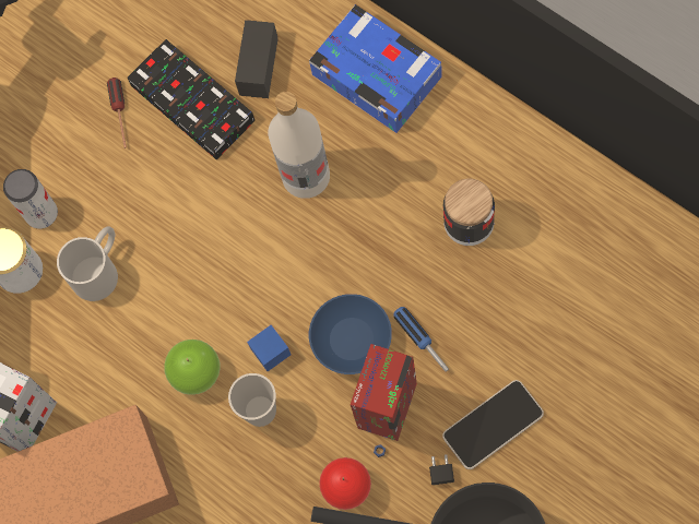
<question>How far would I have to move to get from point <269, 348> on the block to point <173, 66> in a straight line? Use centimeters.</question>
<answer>~49 centimetres</answer>
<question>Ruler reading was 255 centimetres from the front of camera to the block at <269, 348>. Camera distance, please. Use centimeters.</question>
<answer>255 centimetres</answer>
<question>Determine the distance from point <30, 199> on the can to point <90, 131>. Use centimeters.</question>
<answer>~21 centimetres</answer>
